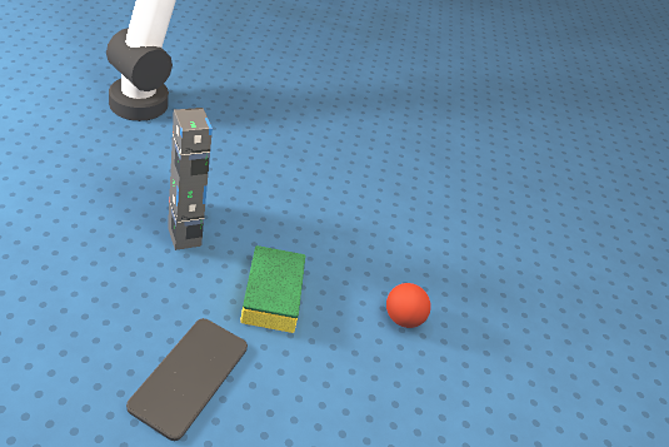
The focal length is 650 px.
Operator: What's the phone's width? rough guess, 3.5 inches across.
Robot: about 2.8 inches
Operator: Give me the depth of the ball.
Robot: about 32.4 inches
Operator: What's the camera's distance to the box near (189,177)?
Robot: about 32.9 inches
